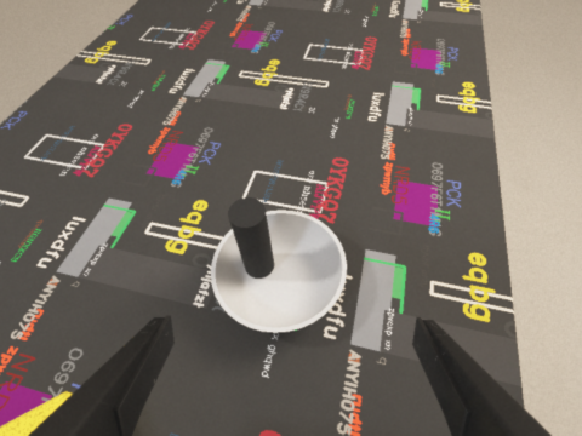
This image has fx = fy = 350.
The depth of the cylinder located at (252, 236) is 9 in.
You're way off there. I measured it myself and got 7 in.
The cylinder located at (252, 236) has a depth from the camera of 7 in.
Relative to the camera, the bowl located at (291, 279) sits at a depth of 9 in.
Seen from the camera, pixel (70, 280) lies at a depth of 9 in.
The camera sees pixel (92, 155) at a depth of 12 in.
